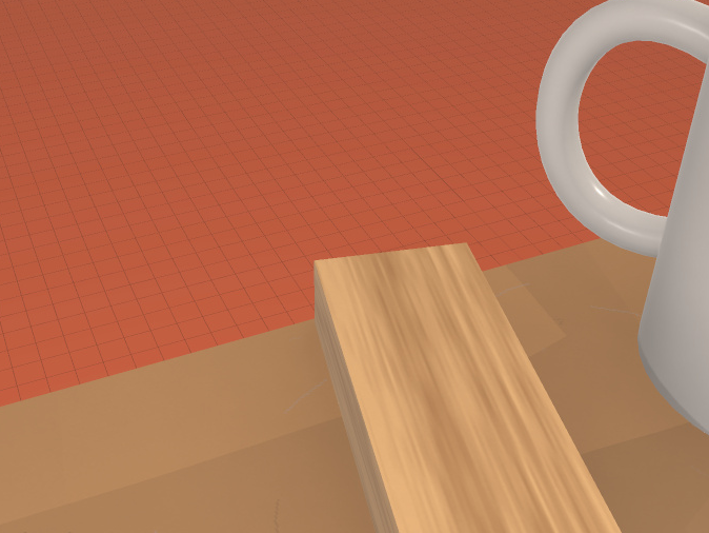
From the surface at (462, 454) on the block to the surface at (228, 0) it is 272.6 cm.
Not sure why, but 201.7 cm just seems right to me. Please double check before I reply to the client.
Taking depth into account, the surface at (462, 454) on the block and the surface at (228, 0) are 272.6 cm apart.
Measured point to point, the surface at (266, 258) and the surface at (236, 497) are 159.4 cm apart.
